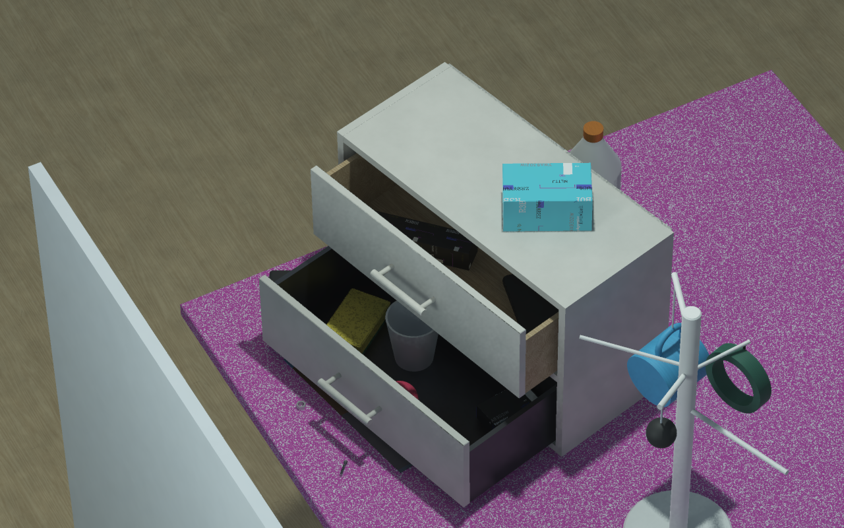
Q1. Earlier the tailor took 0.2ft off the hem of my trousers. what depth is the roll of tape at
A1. Approx. 16.4ft

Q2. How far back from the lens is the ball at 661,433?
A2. Approx. 16.2ft

